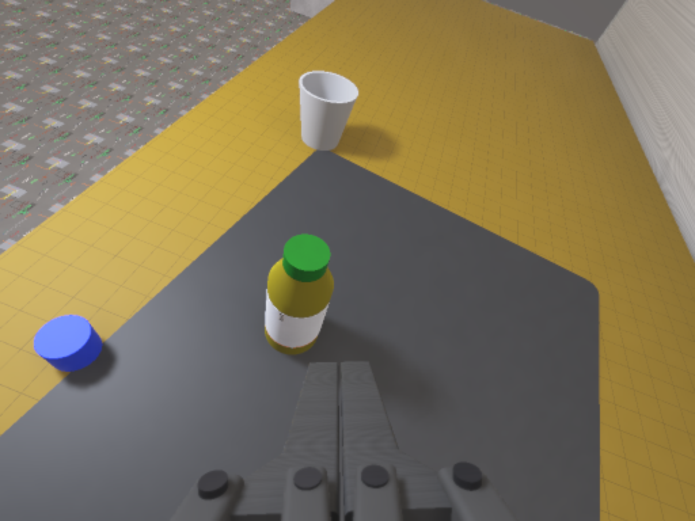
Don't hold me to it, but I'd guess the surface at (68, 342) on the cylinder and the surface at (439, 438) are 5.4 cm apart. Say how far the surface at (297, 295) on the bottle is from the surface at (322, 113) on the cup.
28.2 cm
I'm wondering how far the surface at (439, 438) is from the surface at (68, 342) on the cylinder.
28.4 cm
